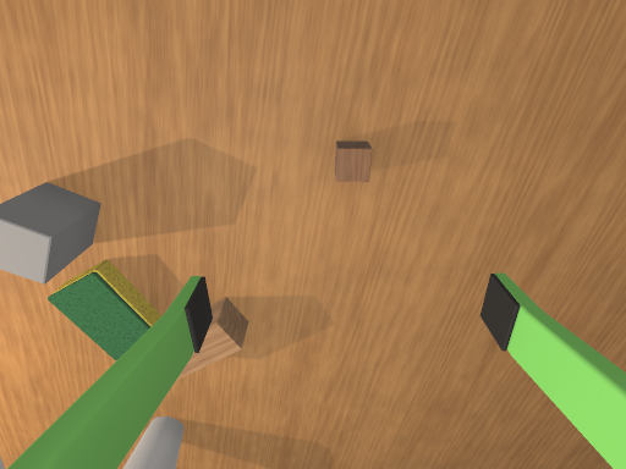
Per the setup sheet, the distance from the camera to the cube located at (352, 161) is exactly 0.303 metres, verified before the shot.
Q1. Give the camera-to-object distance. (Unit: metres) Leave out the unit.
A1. 0.303

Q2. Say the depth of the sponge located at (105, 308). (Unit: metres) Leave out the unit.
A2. 0.377

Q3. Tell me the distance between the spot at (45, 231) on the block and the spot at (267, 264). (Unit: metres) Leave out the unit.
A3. 0.199

